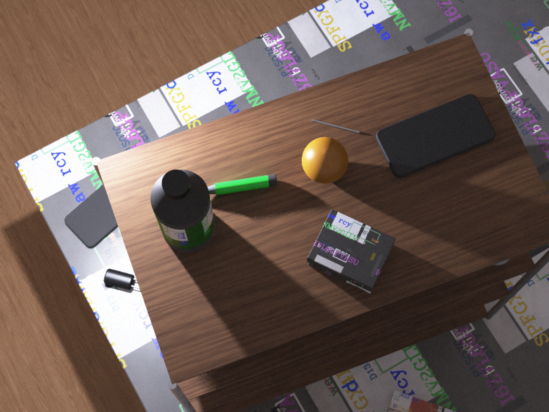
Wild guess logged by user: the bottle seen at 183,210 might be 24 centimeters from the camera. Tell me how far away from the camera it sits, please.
105.6 centimeters.
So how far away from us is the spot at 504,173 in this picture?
120.4 centimeters.
